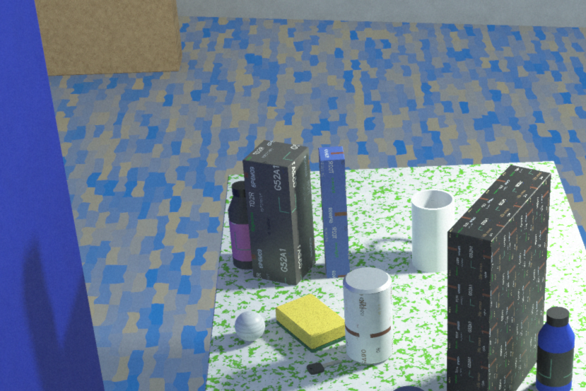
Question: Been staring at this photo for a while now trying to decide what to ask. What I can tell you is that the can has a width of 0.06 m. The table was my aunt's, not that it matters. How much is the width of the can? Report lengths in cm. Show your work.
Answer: Real size ~ 6.0 cm, as given
No estimate is needed, so the answer is 6.0 cm.
